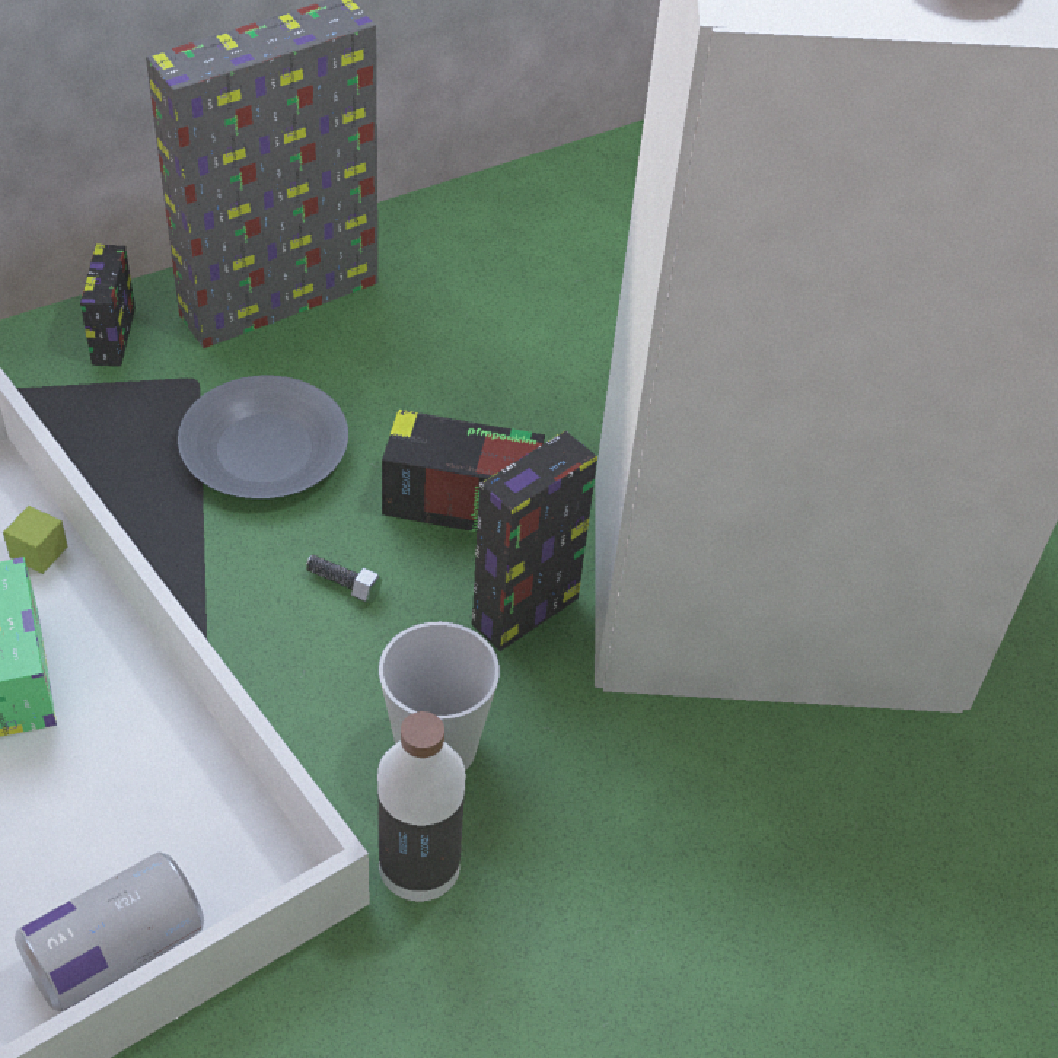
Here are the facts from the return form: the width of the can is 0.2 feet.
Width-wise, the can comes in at 0.2 feet.
